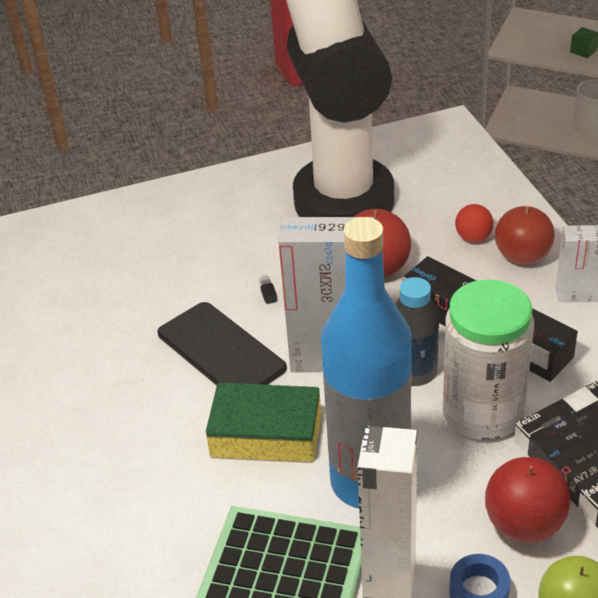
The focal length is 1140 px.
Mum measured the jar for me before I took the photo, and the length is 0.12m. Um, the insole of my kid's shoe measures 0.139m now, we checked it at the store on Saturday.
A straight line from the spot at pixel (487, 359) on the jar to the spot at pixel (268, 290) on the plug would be 0.246m long.
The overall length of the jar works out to 0.12m.
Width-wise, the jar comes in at 0.06m.
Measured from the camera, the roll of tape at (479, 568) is 0.75m away.
